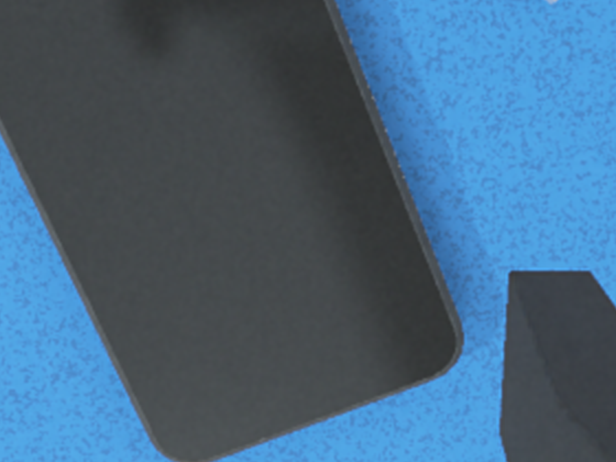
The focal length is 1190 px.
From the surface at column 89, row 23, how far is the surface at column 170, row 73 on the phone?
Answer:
Somewhere around 1.9 centimetres.
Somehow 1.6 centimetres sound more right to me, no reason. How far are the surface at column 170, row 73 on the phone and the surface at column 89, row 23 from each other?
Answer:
Estimated: 1.9 centimetres.
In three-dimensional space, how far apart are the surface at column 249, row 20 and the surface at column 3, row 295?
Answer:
It's about 8.5 centimetres.
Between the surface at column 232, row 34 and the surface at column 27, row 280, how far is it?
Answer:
7.4 centimetres
